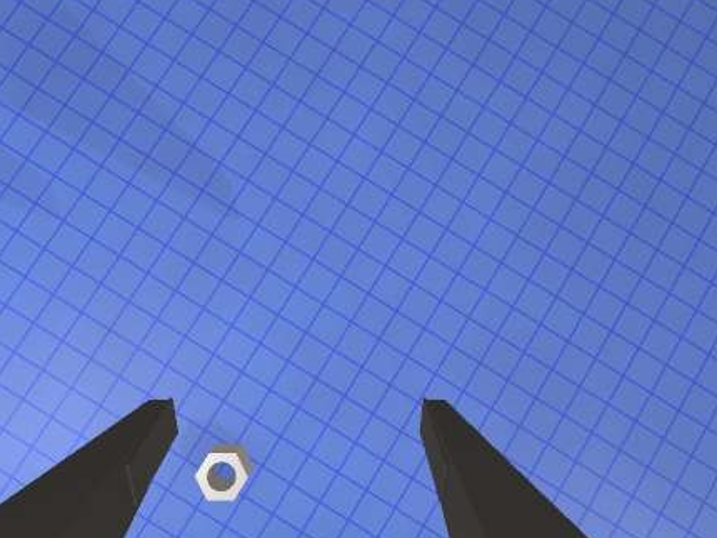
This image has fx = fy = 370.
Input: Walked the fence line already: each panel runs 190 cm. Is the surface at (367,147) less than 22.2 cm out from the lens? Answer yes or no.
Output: Yes
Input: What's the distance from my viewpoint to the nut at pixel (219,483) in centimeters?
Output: 15.7 cm or so.
